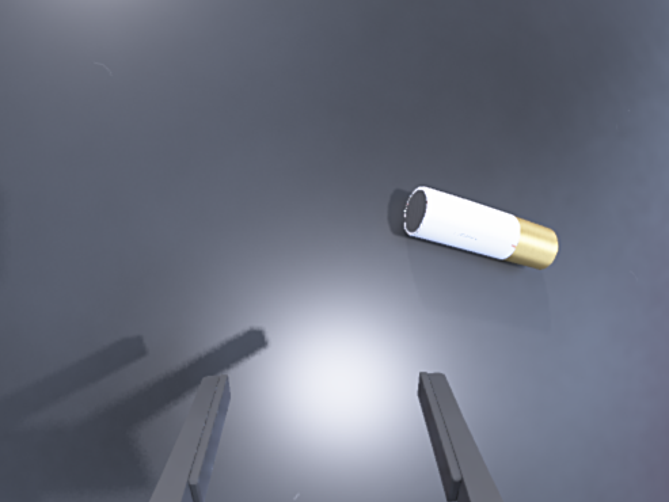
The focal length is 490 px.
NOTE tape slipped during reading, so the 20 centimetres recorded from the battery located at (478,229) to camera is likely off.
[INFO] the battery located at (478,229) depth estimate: 17.8 centimetres
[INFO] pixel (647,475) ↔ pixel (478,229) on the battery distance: 19.5 centimetres
